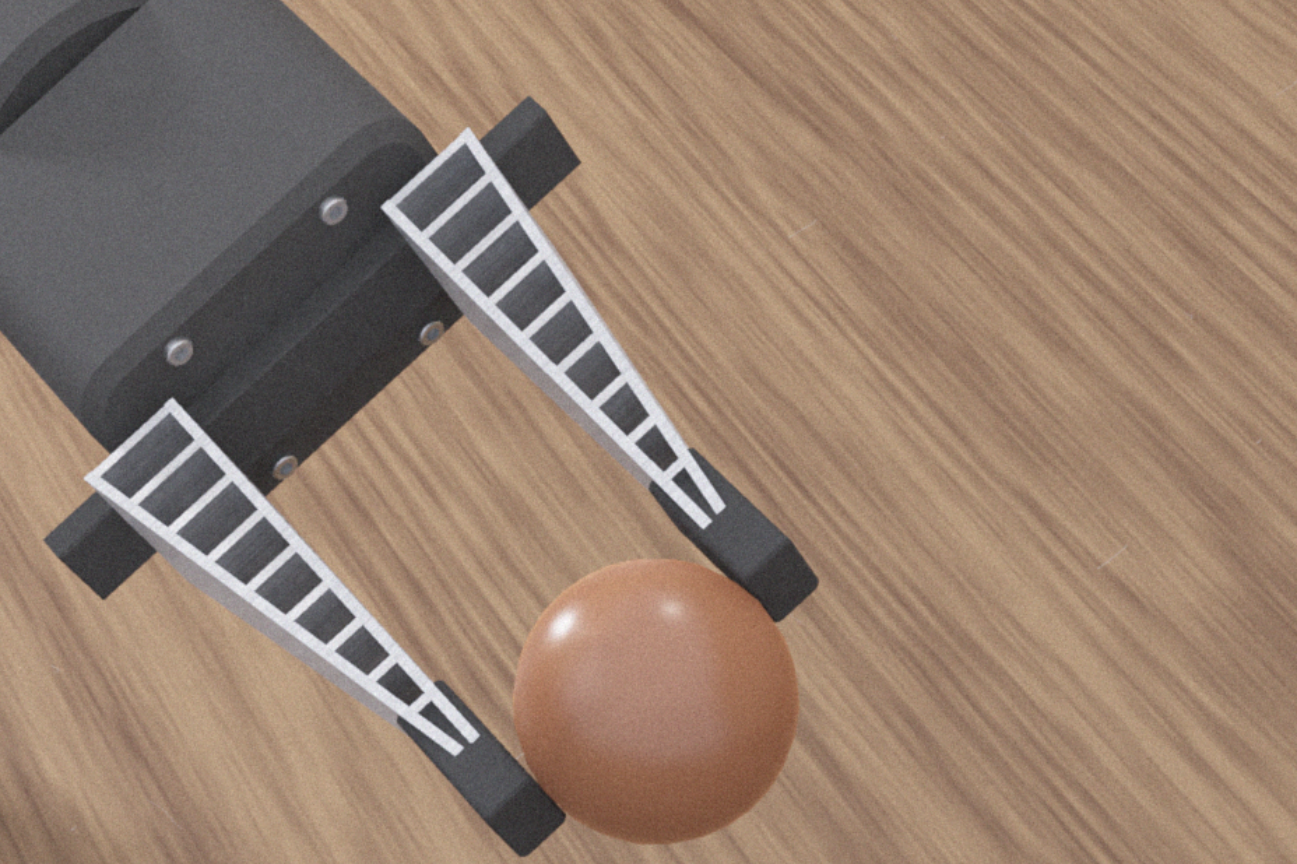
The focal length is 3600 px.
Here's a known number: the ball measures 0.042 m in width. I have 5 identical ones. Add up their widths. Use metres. 0.21 m.
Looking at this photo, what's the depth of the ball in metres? 0.518 m.
